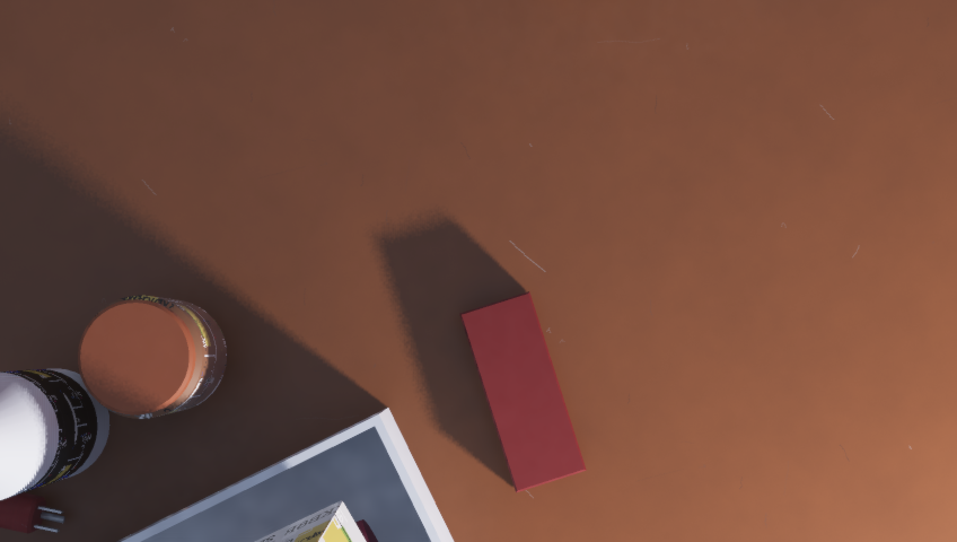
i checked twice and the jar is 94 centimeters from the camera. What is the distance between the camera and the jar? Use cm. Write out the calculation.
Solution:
Depth ≈ 94.0 cm, as given
Answer: 94.0 cm
